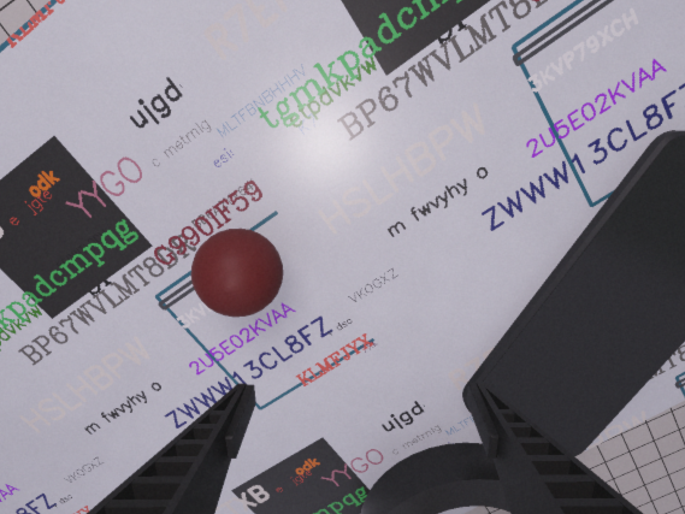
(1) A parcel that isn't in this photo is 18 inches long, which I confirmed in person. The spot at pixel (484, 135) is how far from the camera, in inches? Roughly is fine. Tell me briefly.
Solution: Roughly 7 inches from the viewpoint.
